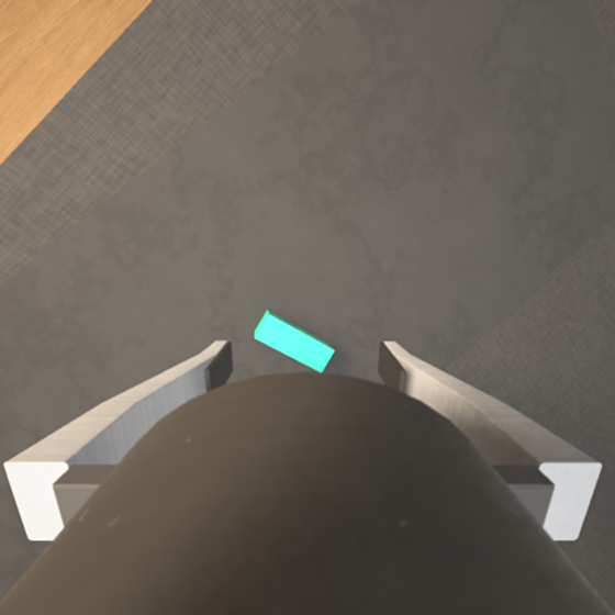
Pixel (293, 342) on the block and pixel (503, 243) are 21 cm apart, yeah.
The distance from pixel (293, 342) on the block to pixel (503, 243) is 21 cm.
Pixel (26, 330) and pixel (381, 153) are 27.9 cm apart.
